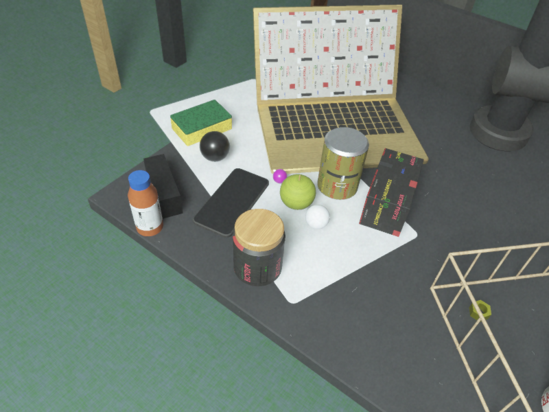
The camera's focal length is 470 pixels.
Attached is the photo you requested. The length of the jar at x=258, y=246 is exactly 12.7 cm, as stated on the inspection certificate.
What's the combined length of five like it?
63.5 cm
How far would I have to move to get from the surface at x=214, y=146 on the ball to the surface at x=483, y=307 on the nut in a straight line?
56.5 cm
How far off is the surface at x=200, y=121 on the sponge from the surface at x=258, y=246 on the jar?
41.2 cm
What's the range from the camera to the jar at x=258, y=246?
69.5 cm
